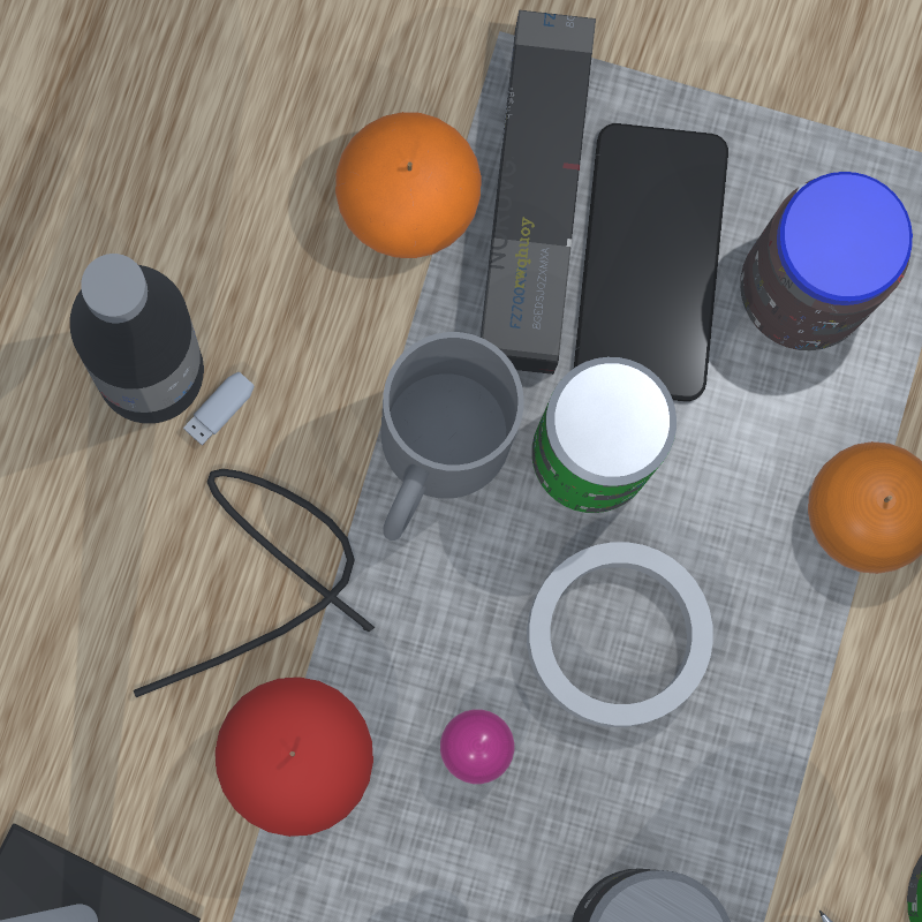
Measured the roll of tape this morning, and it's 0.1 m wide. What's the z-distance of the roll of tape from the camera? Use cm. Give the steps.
Physical size = 10.0 cm (your figure)
Endpoints: (527, 634), (712, 634)
Apparent size = 712 - 527 = 185 px
Focal length ≈ 2730 px
Depth = focal length * physical size / apparent size = 2730 * 10.0 / 185 = 147.6 cm
